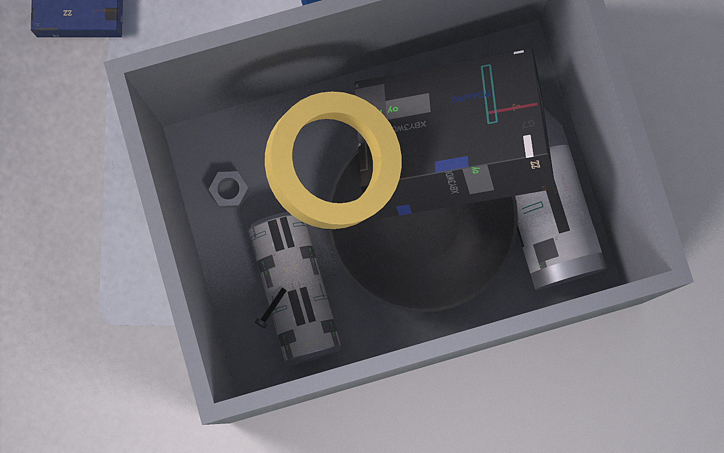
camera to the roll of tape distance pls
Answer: 119.9 cm
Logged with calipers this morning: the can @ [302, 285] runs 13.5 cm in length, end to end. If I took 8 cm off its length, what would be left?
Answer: 5.5 cm
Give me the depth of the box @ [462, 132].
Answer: 123 cm
